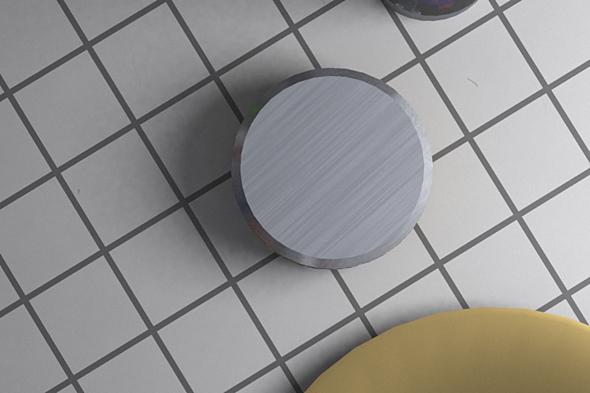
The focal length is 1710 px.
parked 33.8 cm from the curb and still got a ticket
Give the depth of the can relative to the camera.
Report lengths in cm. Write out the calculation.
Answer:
Actual span ≈ 8.4 cm
Edges: (242, 213), (421, 123)
Span in pixels = √((421 - 242)² + (213 - 123)²) = 200 px
Distance = focal length × actual span / span in pixels = 1710 × 8.4 / 200 = 71.8 cm
